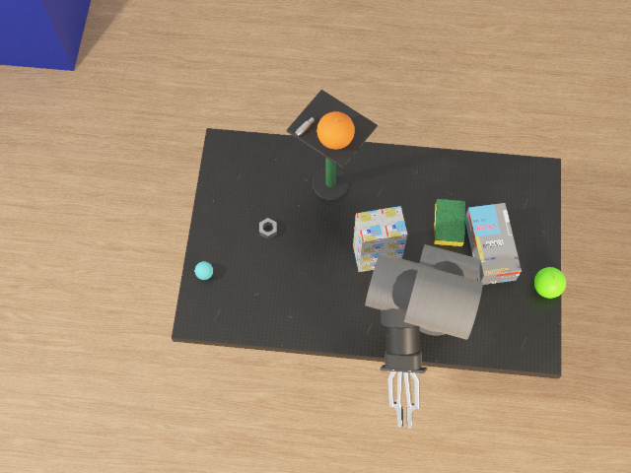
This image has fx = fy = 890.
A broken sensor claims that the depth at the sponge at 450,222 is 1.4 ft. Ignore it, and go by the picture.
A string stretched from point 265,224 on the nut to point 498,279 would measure 1.7 ft.
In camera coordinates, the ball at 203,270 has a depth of 6.4 ft.
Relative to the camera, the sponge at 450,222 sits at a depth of 6.5 ft.
